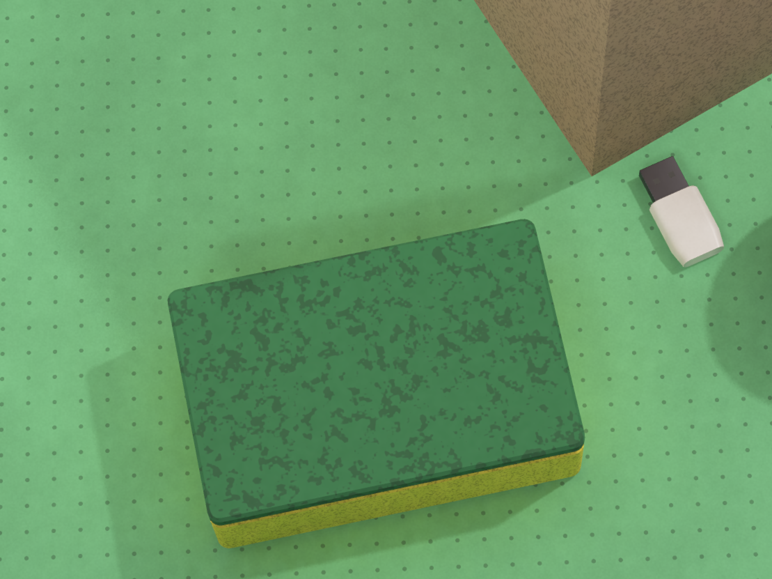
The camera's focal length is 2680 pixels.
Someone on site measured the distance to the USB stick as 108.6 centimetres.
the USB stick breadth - 2.1 centimetres
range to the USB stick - 108.6 centimetres
